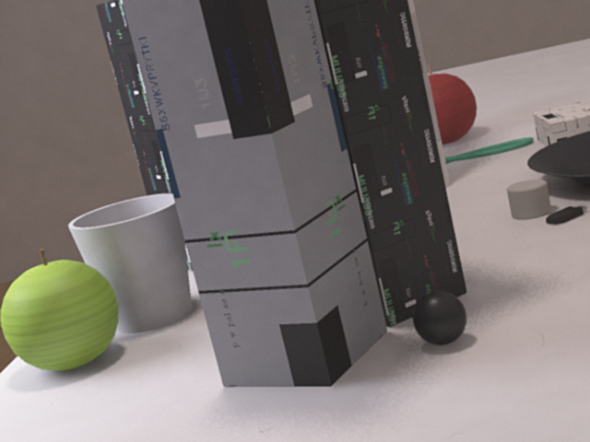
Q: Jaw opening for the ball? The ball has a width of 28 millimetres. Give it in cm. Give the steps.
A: Actual span ≈ 2.8 cm (as stated)
Answer: 2.8 cm
